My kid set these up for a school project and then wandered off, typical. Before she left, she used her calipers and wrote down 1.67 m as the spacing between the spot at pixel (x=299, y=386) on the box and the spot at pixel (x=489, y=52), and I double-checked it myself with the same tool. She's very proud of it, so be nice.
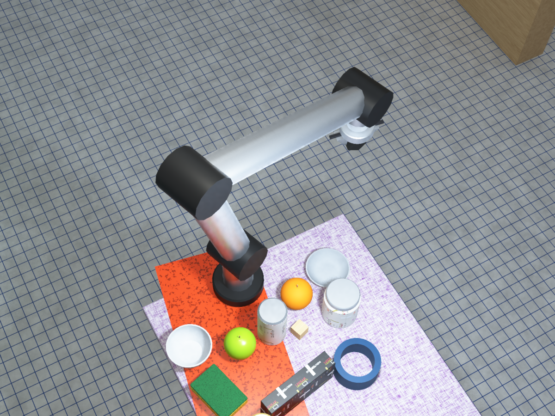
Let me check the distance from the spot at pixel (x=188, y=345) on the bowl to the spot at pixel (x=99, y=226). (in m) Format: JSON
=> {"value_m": 0.94}
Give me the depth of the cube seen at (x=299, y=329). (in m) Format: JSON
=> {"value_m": 1.42}
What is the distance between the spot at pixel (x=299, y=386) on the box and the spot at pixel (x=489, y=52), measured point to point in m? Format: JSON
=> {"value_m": 1.67}
